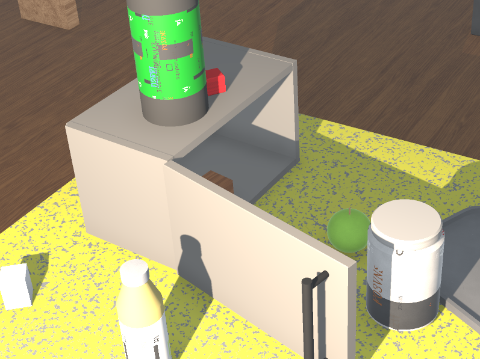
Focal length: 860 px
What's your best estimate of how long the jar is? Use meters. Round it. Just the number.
0.16
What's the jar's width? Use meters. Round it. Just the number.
0.09
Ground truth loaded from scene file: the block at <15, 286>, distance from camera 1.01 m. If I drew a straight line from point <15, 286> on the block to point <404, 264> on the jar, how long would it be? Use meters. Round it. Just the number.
0.46
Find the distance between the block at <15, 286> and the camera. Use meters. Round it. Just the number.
1.01
